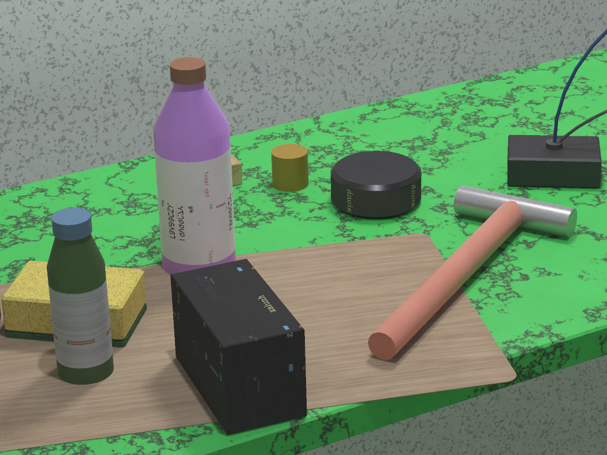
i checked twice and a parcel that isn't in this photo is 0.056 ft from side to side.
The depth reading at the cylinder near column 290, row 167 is 5 ft.
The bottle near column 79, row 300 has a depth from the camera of 4 ft.
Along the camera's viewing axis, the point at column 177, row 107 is 5 ft out.
